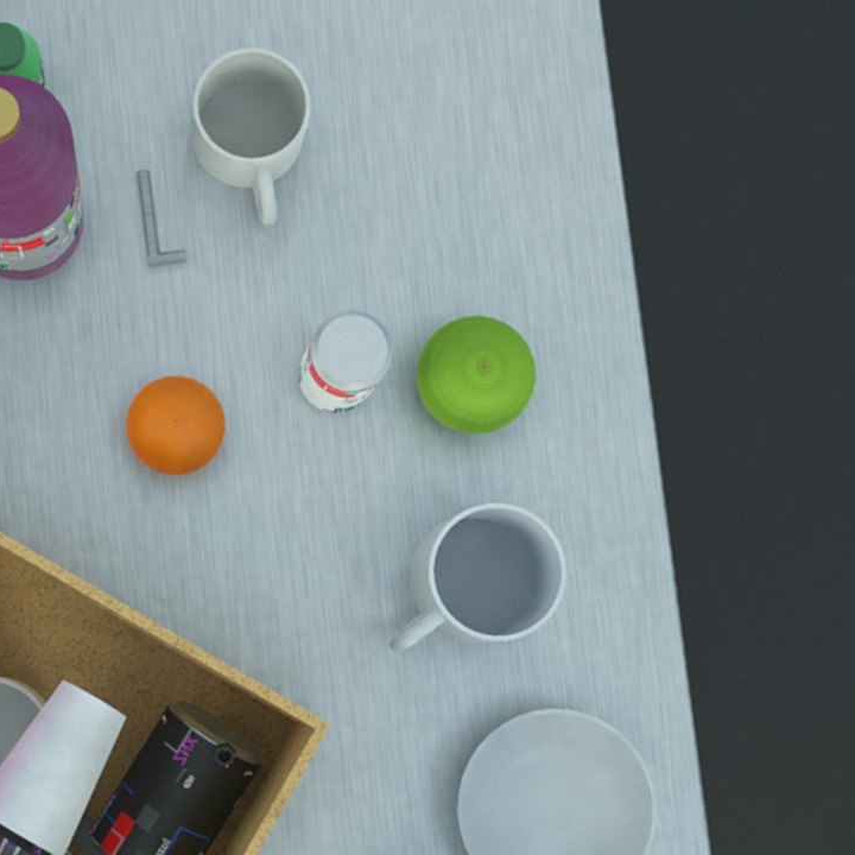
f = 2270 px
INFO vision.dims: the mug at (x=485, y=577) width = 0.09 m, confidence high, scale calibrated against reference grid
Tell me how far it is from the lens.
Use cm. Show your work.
Real size ≈ 9.0 cm (as stated)
Opposite edges: (411, 581), (564, 565)
Size in pixels = √((564 - 411)² + (581 - 565)²) = 154 px
Depth = focal length × real size / size in pixels = 2270 × 9.0 / 154 = 132.7 cm
